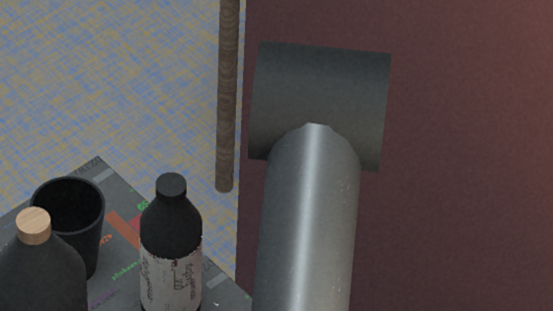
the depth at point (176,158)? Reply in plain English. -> Close to 330 centimeters.
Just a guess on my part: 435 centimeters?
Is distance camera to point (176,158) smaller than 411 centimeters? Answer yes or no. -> Yes
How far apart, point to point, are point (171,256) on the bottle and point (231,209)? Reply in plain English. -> It comes to 116 centimeters.
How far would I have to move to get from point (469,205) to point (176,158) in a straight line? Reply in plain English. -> The distance is about 113 centimeters.
